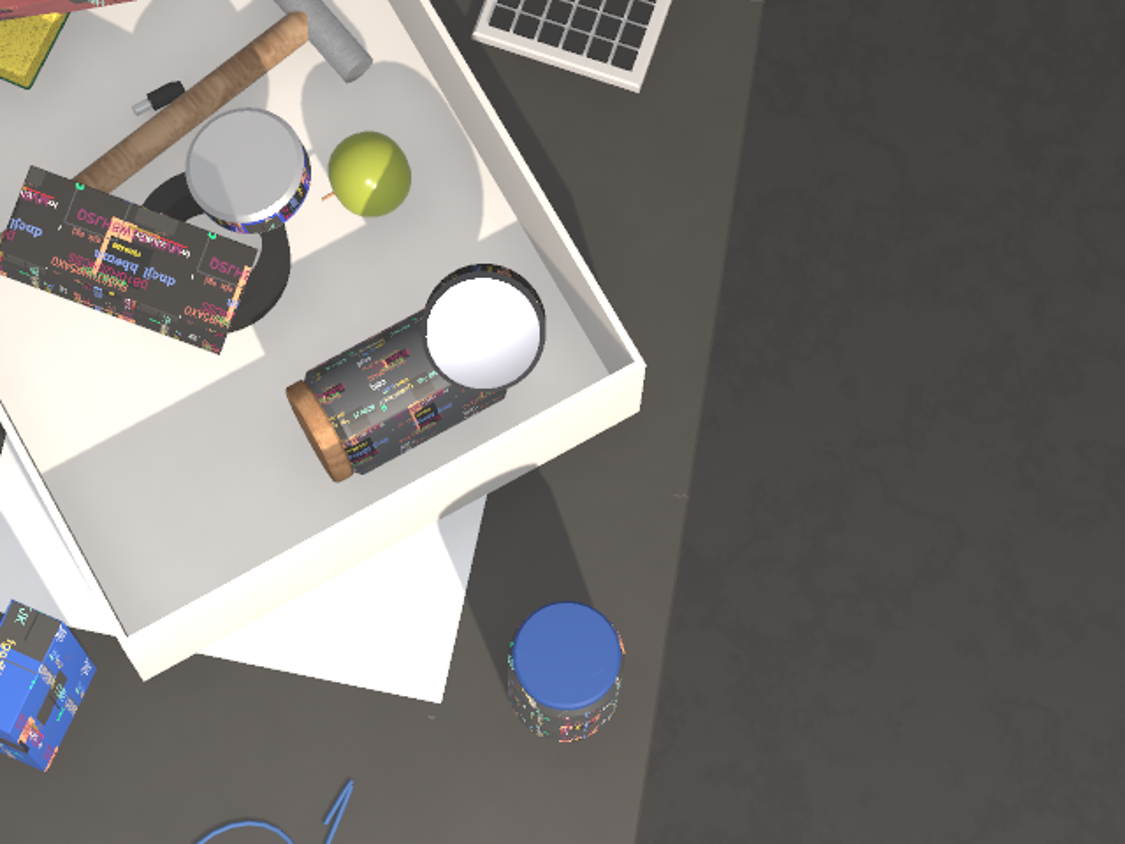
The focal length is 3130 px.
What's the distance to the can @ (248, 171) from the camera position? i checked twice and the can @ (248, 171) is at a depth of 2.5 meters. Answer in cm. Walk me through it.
Depth ≈ 250.0 cm (from the question)
So the depth is 250.0 cm.
